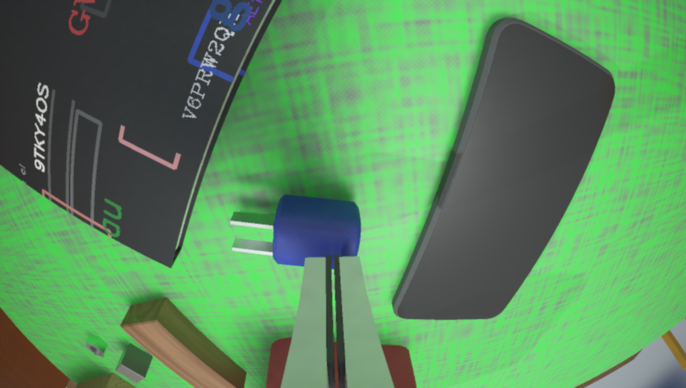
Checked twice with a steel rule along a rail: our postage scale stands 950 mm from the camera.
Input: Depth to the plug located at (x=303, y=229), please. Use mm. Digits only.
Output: 107
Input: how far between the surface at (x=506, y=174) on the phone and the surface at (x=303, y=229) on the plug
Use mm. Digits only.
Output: 86
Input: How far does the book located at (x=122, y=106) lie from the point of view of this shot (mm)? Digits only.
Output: 89
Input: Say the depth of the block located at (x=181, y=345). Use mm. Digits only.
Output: 152
